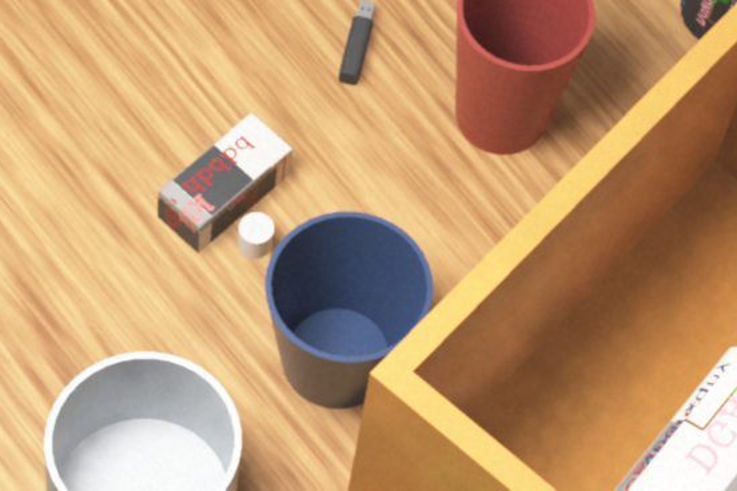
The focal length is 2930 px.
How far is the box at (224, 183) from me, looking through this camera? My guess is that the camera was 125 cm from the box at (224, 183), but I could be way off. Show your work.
Real size ≈ 3.7 cm
Endpoints: (201, 155), (247, 209)
Size in pixels = √((247 - 201)² + (209 - 155)²) = 71 px
Distance from the camera = focal length · real size / size in pixels = 2930 · 3.7 / 71 = 152.7 cm
